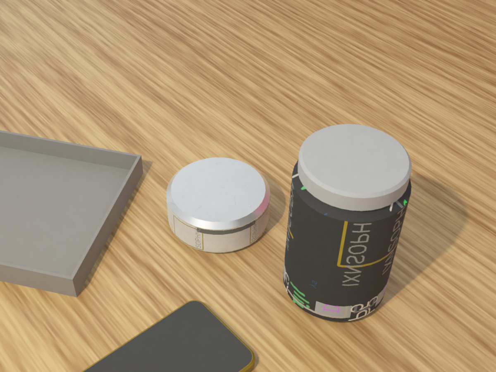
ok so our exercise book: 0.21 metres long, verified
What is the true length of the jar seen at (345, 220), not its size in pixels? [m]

0.143 metres

